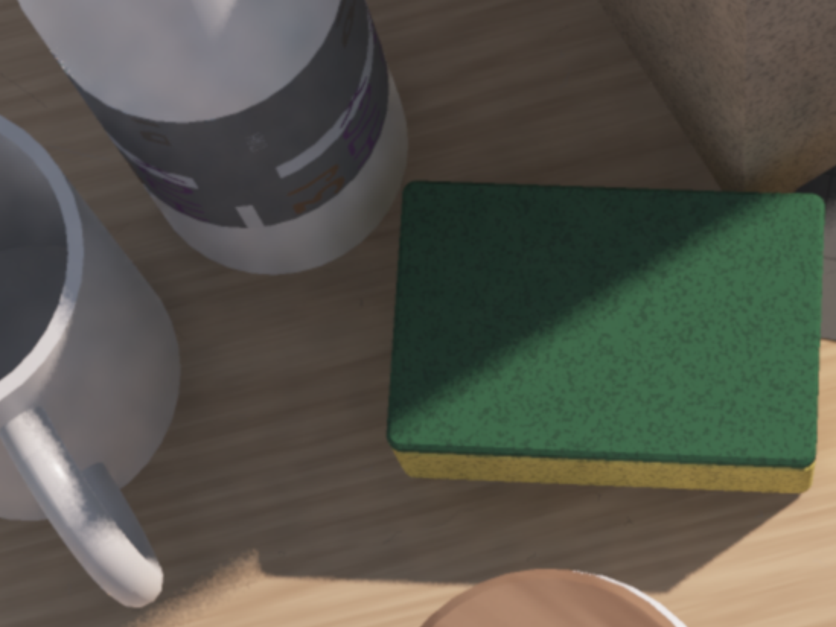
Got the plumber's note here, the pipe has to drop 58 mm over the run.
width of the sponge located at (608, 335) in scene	90 mm.
